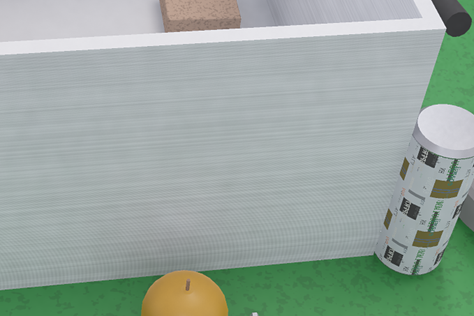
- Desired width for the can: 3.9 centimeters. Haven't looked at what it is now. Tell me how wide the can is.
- Somewhere near 4.8 centimeters.
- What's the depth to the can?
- 70.7 centimeters from the camera.
